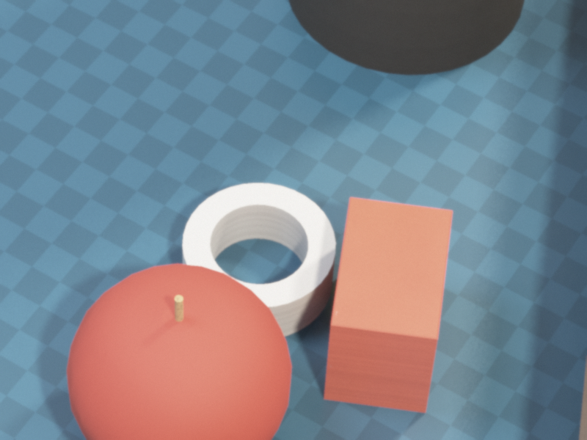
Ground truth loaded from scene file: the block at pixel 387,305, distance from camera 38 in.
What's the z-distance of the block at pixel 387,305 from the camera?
Depth: 38 in.
